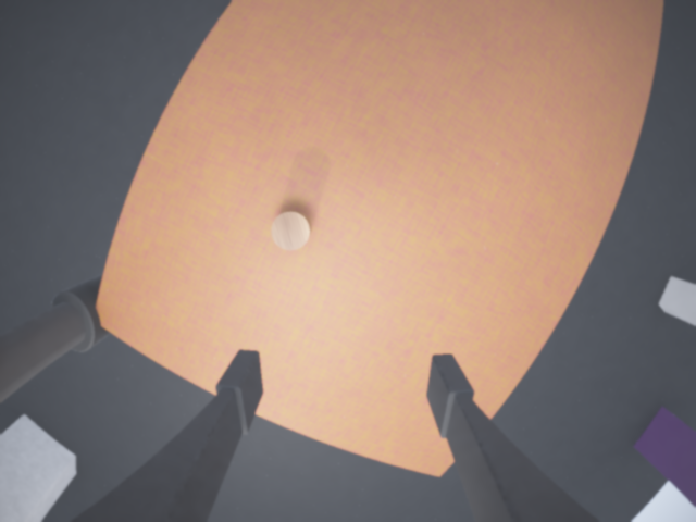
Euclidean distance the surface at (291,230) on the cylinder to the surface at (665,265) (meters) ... 1.995
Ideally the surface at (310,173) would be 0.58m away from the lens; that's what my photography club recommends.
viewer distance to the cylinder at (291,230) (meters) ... 0.315
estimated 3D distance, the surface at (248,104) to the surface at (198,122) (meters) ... 0.06
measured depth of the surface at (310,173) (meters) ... 0.336
